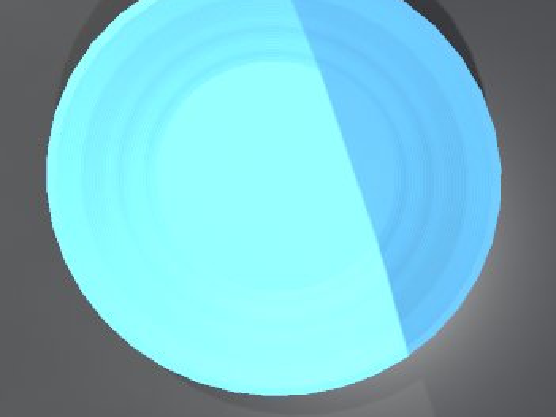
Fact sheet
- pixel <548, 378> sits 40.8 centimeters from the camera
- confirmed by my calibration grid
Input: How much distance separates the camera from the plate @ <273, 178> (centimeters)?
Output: 37.6 centimetres
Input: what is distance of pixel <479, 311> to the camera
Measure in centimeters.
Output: 39.8 centimetres
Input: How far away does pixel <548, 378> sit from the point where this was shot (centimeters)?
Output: 40.8 centimetres
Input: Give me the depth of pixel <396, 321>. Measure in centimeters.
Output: 37.7 centimetres
